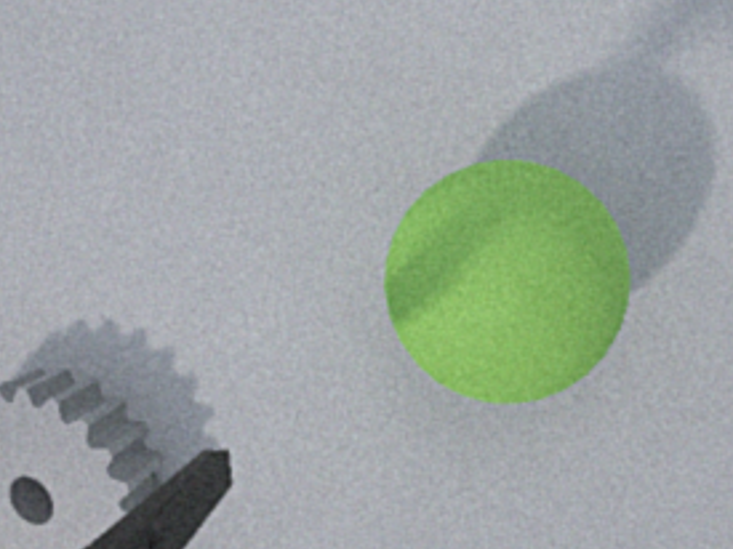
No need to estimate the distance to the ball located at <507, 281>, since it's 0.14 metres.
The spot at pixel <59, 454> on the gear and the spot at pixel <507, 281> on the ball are 0.119 metres apart.
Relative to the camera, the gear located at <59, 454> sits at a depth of 0.19 metres.
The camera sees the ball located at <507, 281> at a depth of 0.14 metres.
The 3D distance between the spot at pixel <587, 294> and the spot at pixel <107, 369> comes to 0.128 metres.
